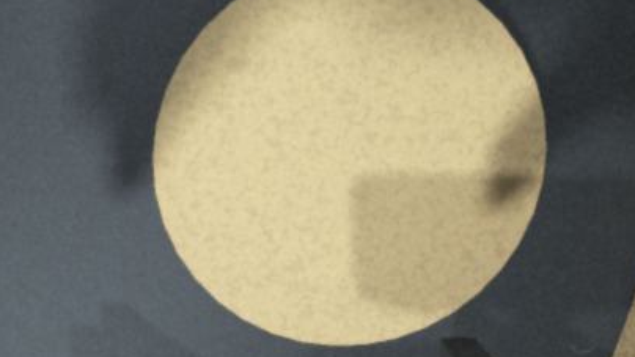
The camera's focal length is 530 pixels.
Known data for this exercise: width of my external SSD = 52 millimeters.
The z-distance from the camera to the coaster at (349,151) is 126 millimeters.
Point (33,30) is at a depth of 115 millimeters.
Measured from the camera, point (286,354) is 142 millimeters away.
